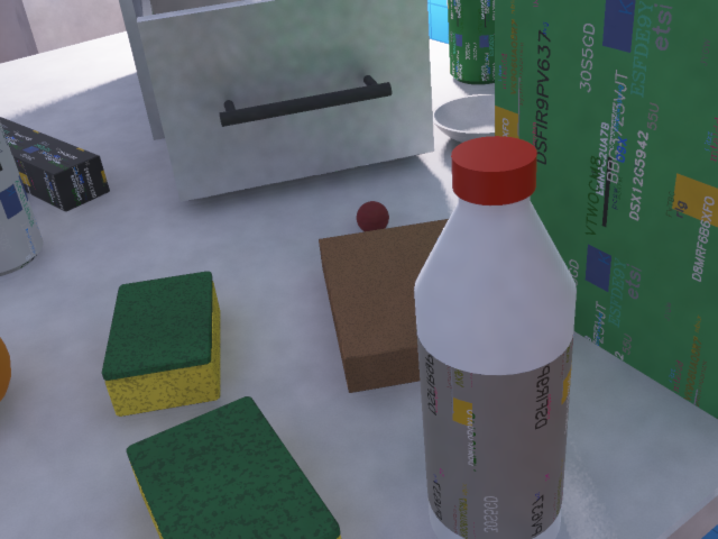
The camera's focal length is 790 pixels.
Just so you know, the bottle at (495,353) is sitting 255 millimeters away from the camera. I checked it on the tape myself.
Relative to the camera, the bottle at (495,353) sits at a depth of 255 millimeters.
